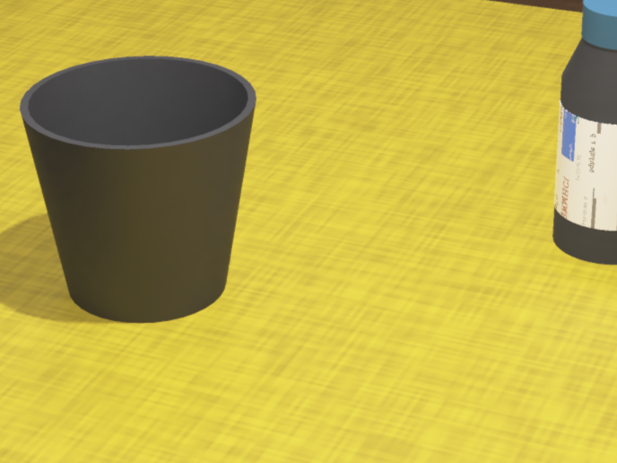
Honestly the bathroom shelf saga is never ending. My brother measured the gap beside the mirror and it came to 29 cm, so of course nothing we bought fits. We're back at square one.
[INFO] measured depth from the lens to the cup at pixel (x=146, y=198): 64 cm
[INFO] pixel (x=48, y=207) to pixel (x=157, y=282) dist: 5 cm
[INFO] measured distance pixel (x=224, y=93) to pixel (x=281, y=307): 8 cm
